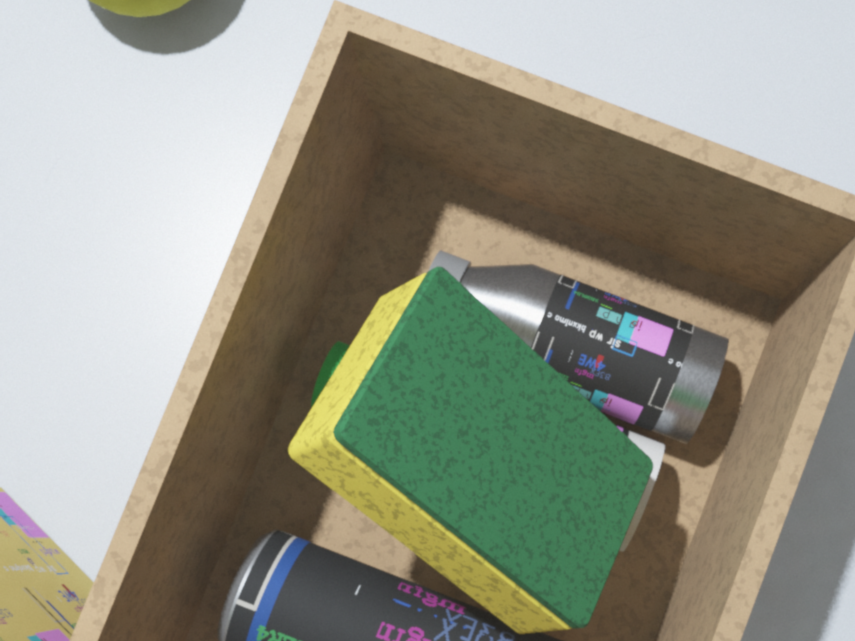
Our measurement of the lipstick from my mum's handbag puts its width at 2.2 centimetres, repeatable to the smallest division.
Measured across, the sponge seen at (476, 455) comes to 8 centimetres.
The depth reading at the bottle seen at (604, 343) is 45 centimetres.
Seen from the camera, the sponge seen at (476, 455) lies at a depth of 37 centimetres.
